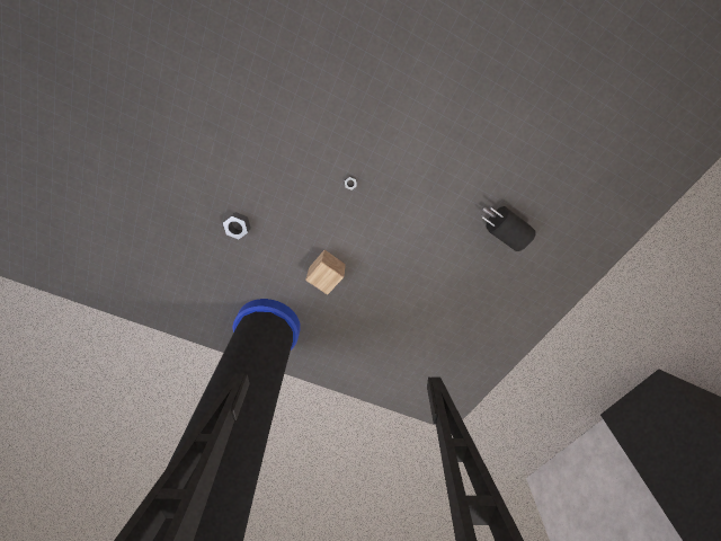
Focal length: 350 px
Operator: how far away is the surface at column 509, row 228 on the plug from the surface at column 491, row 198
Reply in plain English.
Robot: Around 4.2 centimetres.
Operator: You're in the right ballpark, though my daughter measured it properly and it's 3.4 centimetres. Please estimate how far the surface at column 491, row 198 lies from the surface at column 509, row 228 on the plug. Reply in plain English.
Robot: I'll go with the given 3.4 centimetres.
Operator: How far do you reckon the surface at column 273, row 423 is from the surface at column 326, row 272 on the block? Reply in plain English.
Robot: I get 129.5 centimetres.
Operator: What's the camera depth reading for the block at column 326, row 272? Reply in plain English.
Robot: It's 33.8 centimetres away.
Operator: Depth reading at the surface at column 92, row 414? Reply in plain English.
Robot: It's 142.7 centimetres away.
